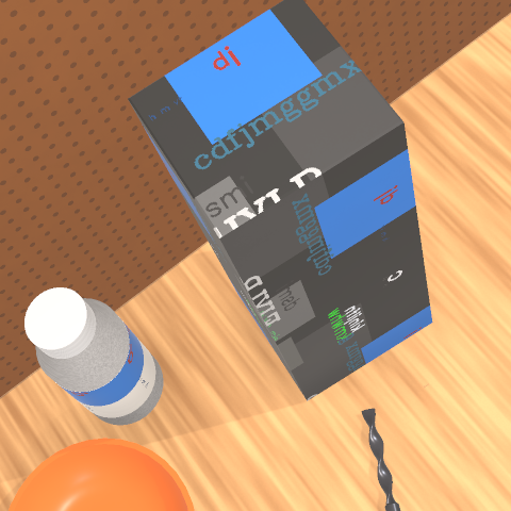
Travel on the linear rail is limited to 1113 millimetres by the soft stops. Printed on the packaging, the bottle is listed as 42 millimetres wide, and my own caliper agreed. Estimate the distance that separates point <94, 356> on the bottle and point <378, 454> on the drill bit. 147 millimetres
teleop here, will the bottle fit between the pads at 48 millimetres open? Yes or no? Yes
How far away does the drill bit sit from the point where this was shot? 524 millimetres
